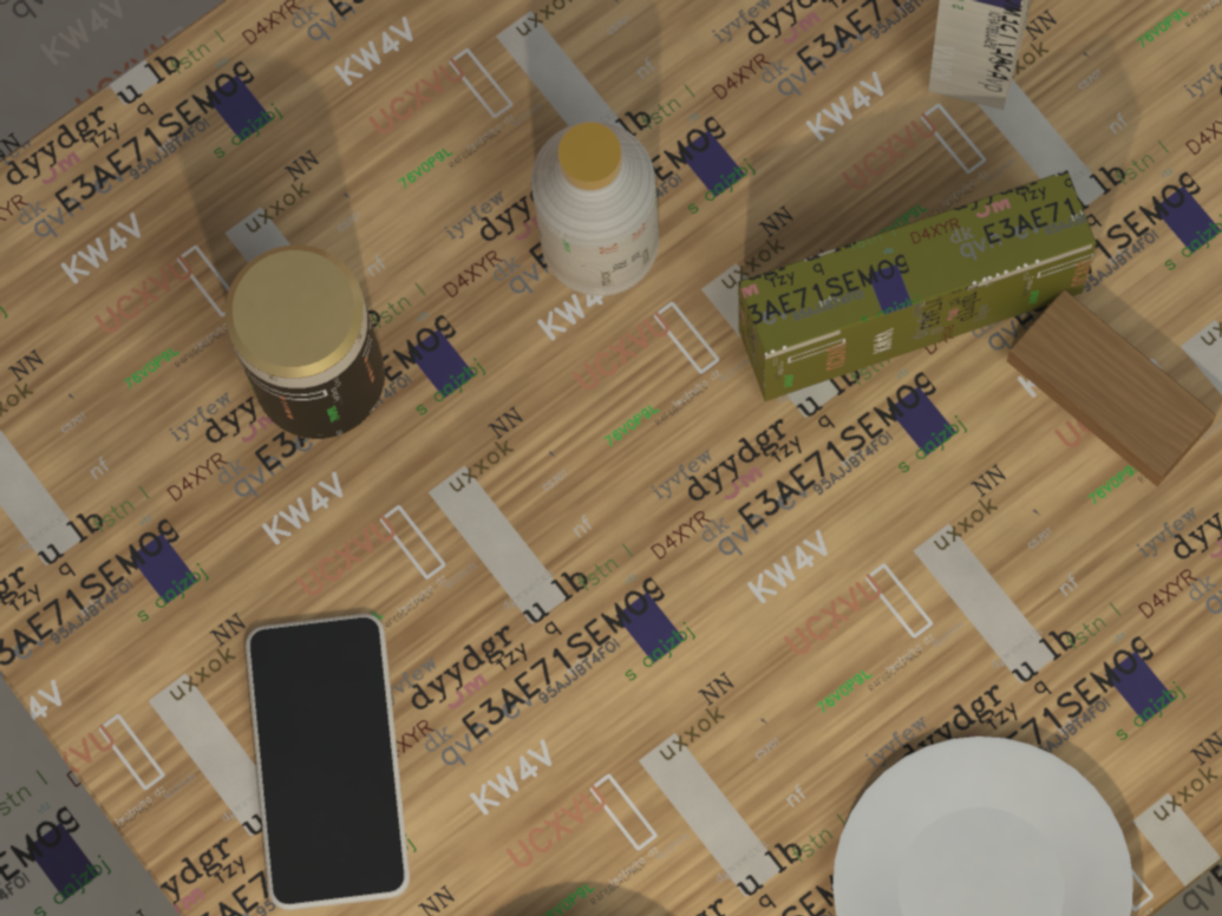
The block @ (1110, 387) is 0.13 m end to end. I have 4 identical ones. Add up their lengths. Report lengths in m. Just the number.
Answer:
0.52
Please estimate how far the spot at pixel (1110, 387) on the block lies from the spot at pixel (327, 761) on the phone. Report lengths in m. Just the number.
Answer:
0.56
